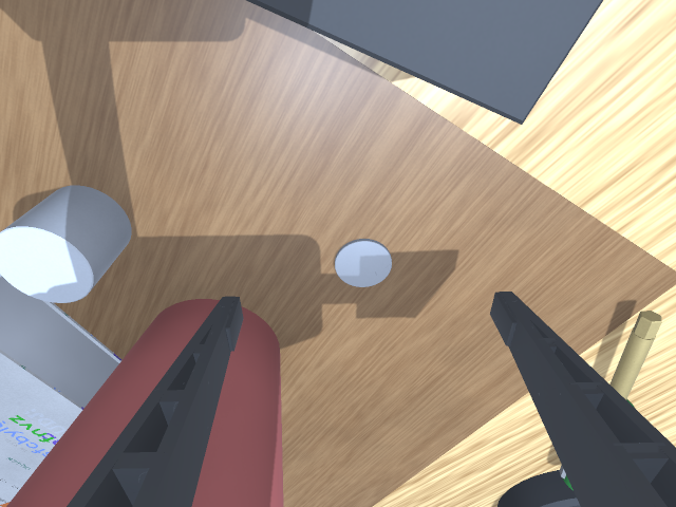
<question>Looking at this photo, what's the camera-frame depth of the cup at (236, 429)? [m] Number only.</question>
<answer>0.128</answer>
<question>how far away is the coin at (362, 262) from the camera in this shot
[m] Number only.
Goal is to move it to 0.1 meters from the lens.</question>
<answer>0.164</answer>
